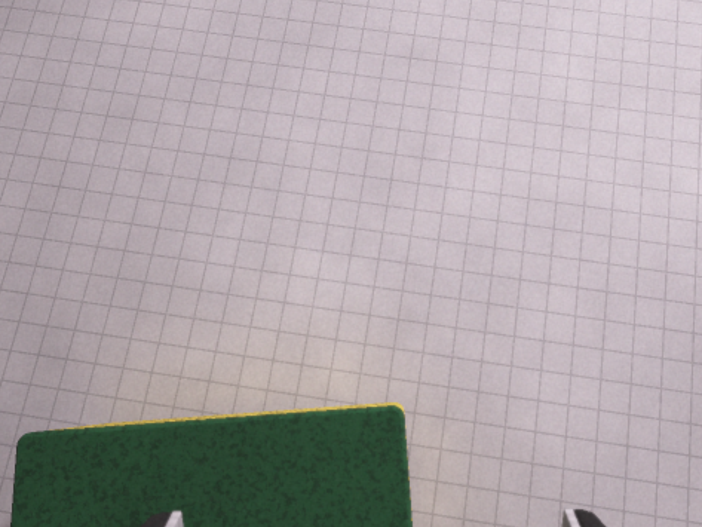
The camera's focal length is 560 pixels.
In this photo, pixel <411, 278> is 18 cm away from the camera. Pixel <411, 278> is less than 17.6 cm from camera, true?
No.

